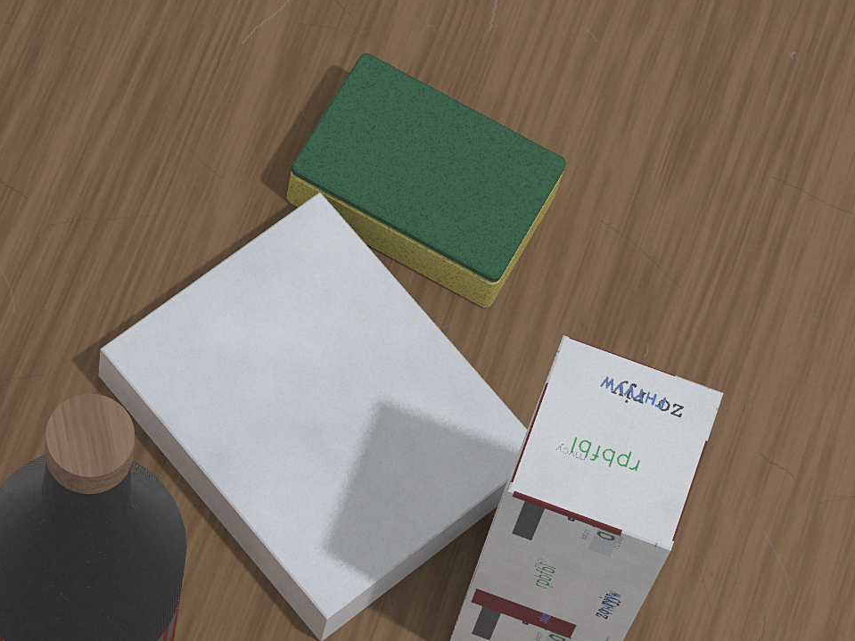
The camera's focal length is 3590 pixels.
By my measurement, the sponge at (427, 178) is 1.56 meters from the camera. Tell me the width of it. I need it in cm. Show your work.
Distance ≈ 156.0 cm (your figure)
Edge pixels: (383, 253), (464, 105)
Span in pixels = √((464 - 383)² + (253 - 105)²) = 169 px
Actual span = distance × span in pixels / focal length = 156.0 × 169 / 3590 = 7.3 cm
